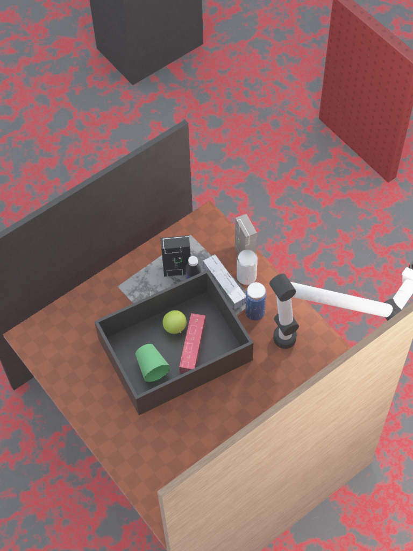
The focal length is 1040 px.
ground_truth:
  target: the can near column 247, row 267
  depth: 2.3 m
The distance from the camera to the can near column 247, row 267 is 2.3 m.
